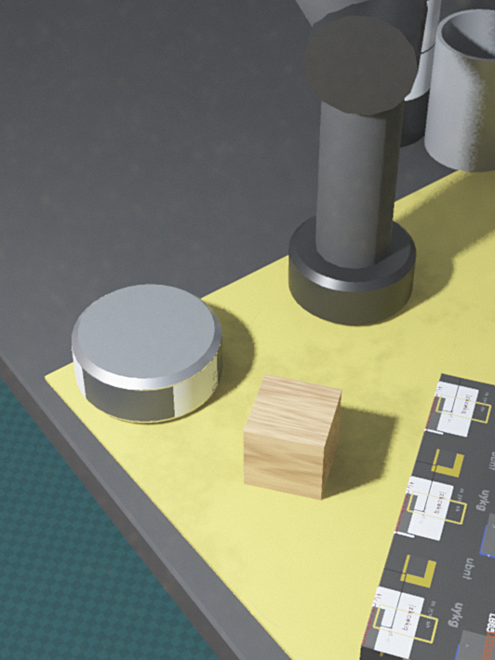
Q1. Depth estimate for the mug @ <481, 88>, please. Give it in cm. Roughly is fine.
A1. 83 cm

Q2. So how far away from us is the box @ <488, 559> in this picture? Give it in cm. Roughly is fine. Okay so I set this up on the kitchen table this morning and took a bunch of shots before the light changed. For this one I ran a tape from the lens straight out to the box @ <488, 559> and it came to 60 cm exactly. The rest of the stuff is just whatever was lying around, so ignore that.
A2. 60 cm

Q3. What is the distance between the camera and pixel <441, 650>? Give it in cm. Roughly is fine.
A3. 57 cm

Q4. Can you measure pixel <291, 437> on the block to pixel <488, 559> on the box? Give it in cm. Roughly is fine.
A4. 12 cm

